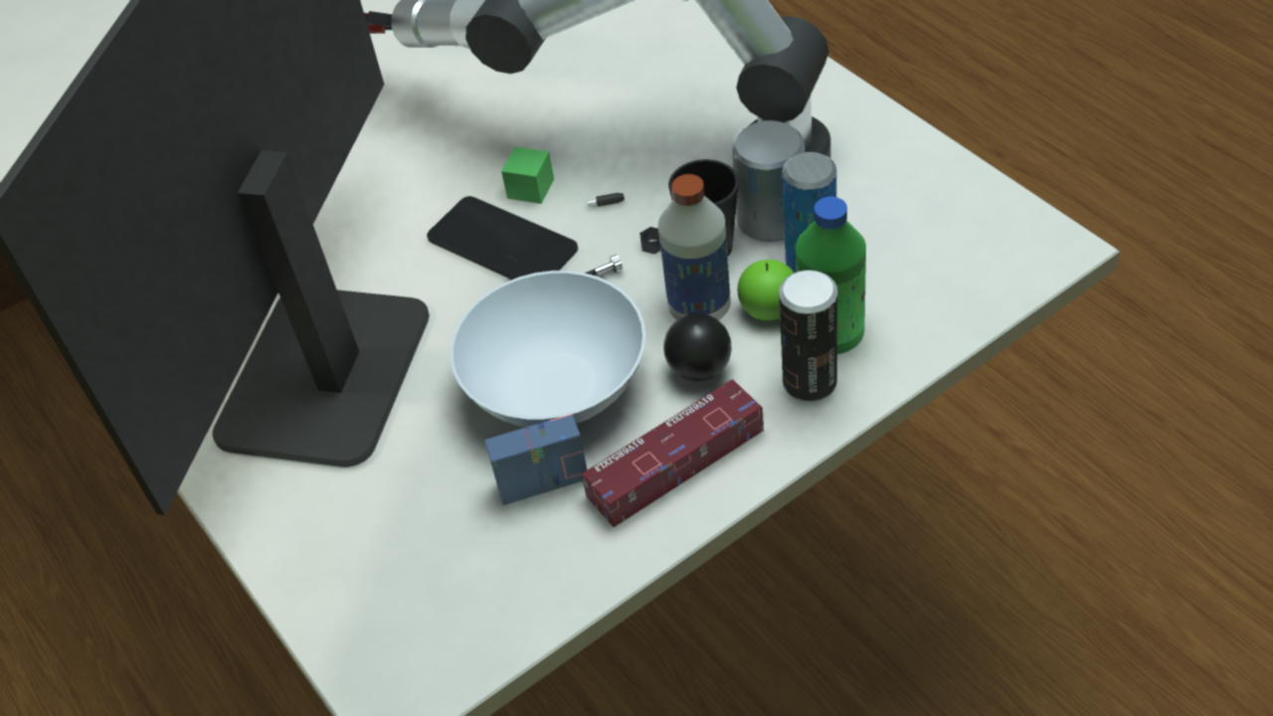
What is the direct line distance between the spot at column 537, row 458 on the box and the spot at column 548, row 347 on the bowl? Just about 0.18 metres.
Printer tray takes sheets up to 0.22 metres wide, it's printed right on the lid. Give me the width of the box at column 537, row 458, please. 0.08 metres, roughly.
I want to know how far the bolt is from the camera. The bolt sits about 1.58 metres away.
